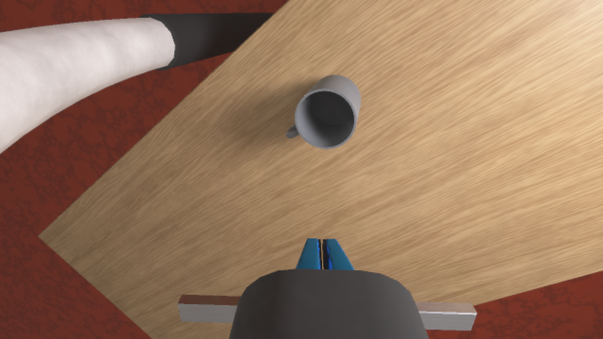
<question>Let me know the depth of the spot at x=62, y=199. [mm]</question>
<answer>1999</answer>
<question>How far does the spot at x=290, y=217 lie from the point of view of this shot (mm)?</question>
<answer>651</answer>
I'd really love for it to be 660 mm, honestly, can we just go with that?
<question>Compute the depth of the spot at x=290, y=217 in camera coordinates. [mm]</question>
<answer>651</answer>
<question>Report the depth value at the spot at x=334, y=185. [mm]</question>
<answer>593</answer>
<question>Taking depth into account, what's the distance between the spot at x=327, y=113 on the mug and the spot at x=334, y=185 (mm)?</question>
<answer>142</answer>
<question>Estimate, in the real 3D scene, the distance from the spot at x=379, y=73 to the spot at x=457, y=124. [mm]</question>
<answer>149</answer>
